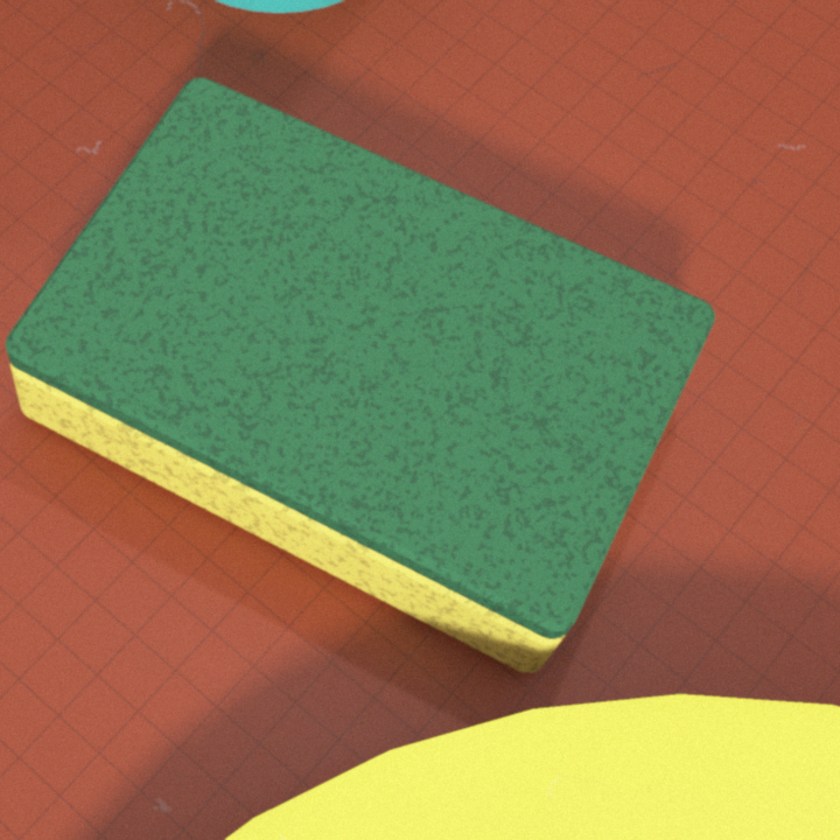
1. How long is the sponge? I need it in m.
0.103m
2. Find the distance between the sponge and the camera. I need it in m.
0.244m
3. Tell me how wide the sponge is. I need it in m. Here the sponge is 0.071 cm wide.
That 0.071 cm doesn't fit this picture. I'd estimate 0.071m.
